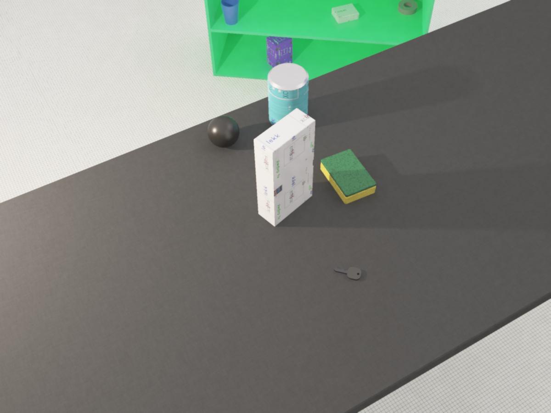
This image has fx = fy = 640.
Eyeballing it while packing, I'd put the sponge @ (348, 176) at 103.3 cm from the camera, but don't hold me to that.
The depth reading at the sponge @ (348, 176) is 110.7 cm.
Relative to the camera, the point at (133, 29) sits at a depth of 260.8 cm.
